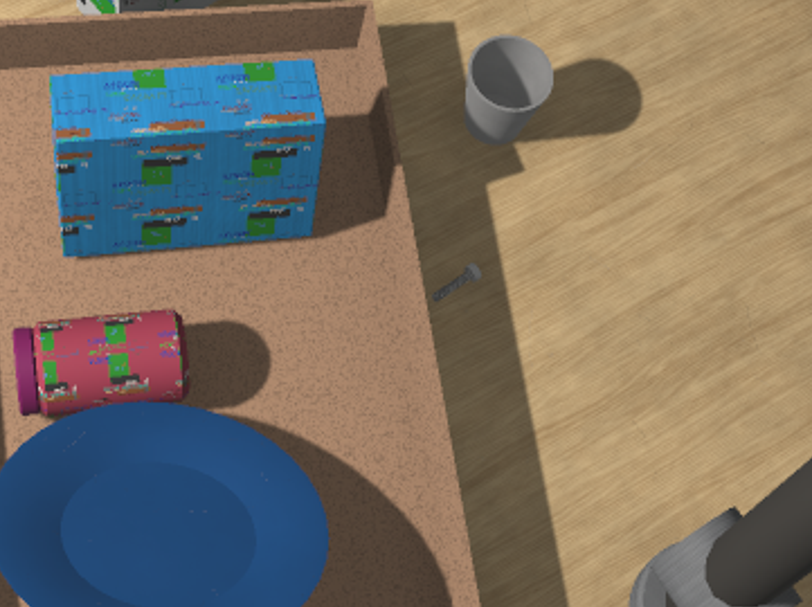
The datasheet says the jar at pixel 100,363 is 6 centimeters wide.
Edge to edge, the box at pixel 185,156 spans 19 centimeters.
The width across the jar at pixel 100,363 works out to 6 centimeters.
